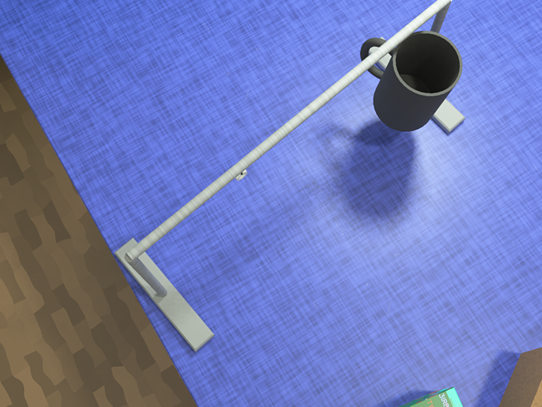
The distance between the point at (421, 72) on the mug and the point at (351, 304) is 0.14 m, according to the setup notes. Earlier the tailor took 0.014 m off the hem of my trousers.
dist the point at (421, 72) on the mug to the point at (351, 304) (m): 0.14
